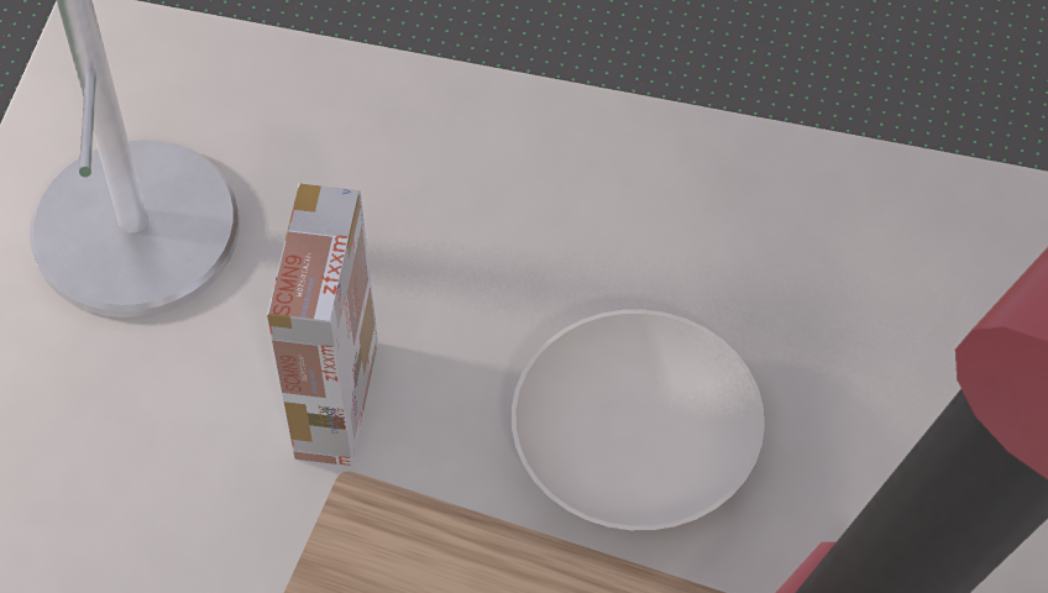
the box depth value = 1.3 metres
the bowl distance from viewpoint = 1.45 metres
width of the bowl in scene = 0.16 metres
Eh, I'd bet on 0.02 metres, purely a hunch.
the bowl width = 0.16 metres
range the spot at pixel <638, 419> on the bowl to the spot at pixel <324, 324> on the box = 0.25 metres
